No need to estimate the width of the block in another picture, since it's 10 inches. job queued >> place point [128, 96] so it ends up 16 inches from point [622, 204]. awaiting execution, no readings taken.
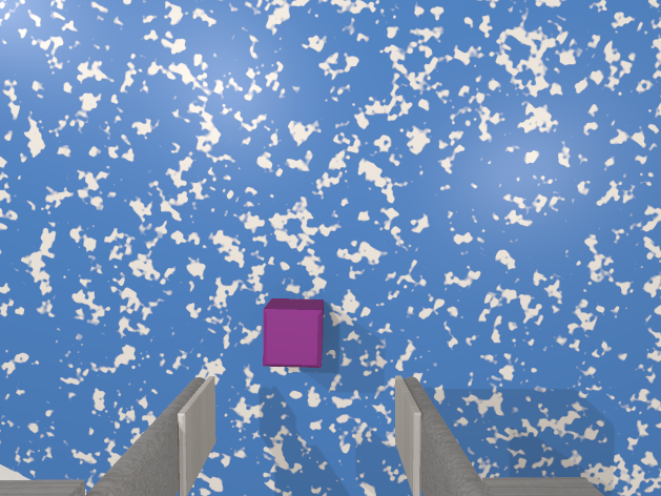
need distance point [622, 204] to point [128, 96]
7.6 inches
